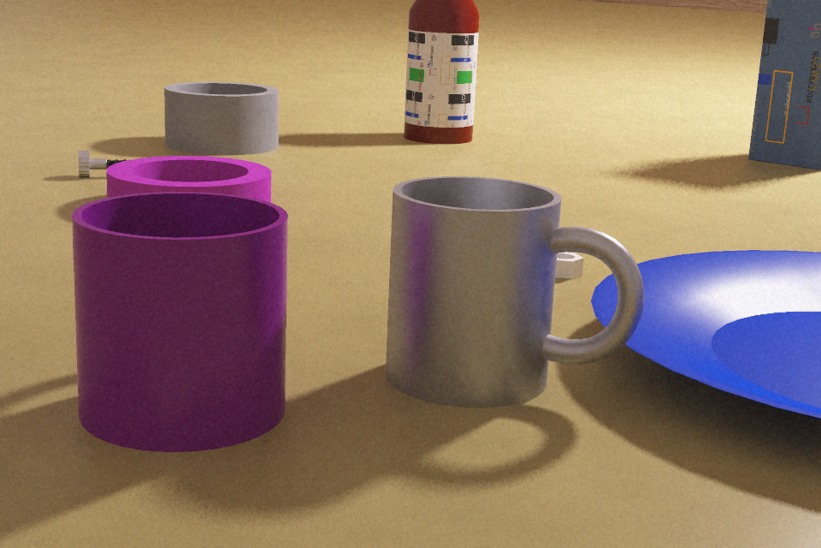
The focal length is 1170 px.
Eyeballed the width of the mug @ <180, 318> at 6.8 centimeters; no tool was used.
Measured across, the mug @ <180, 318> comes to 7.3 centimeters.
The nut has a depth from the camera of 63.8 centimeters.
